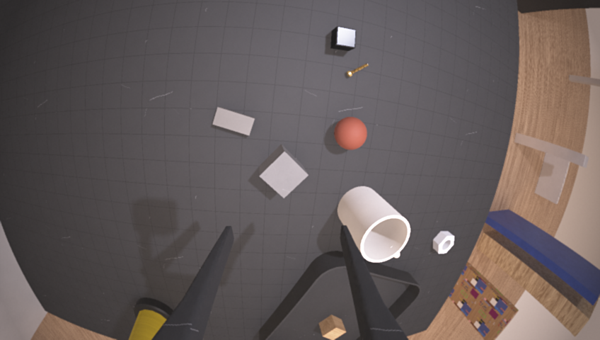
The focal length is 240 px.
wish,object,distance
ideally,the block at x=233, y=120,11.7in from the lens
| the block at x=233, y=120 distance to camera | 10.2in |
